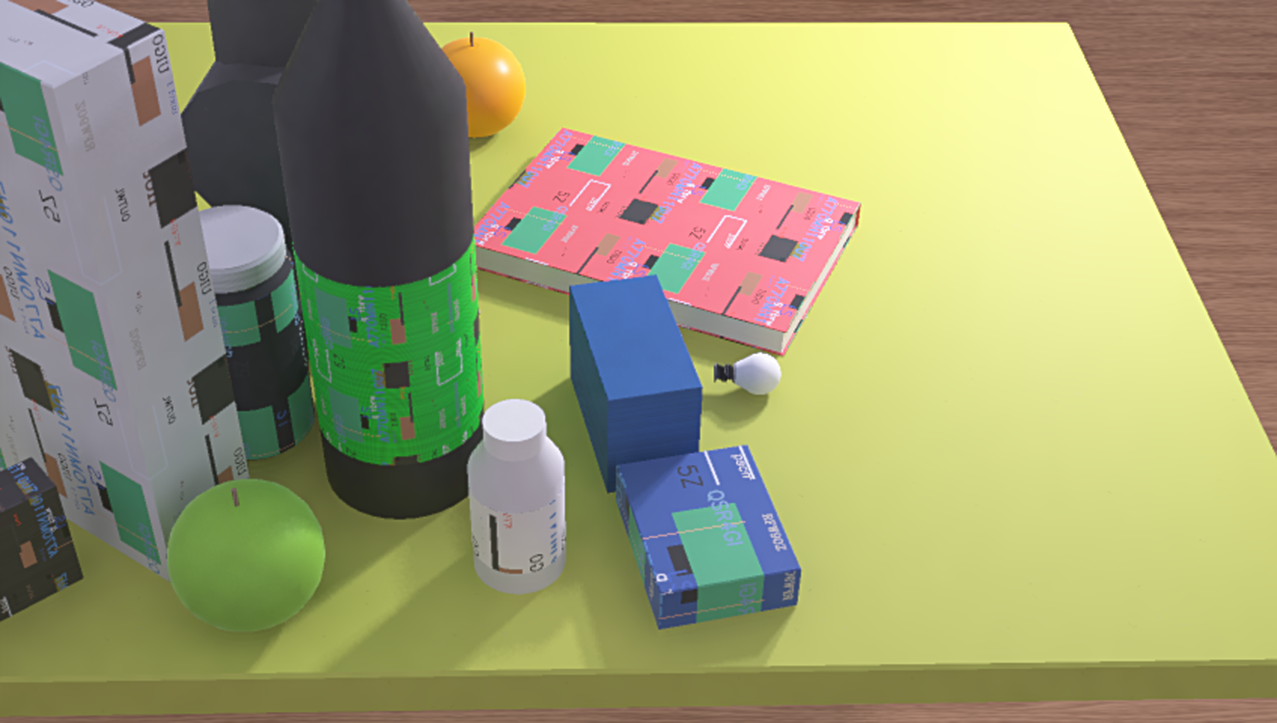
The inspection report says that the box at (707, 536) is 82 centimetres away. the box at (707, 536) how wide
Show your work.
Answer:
Distance = 82.0 cm (from the question)
Edge pixels: (632, 548), (779, 522)
Span in the image = sqrt((779 - 632)^2 + (548 - 522)^2) = 149 px
Focal length: about 1620 px
Actual span = distance * span in the image / focal length = 82.0 * 149 / 1620 = 7.5 cm
